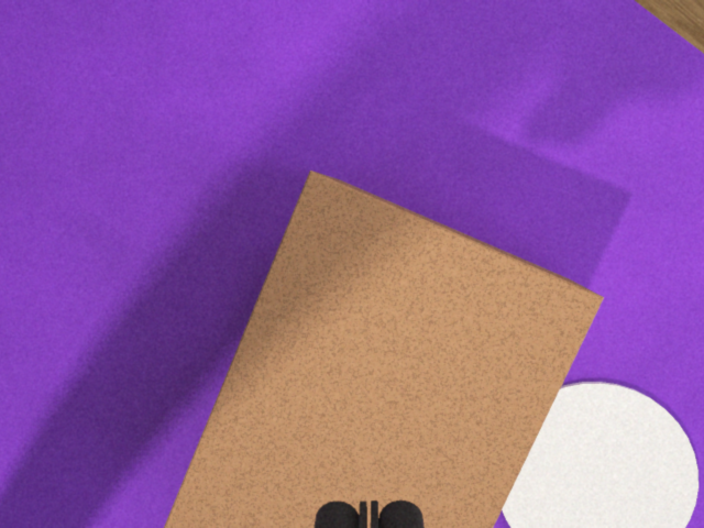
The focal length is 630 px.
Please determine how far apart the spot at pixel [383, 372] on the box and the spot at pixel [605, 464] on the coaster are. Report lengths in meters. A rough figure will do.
0.14 meters
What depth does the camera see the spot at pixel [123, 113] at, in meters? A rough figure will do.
0.34 meters
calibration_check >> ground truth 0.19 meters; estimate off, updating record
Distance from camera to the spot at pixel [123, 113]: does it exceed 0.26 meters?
no
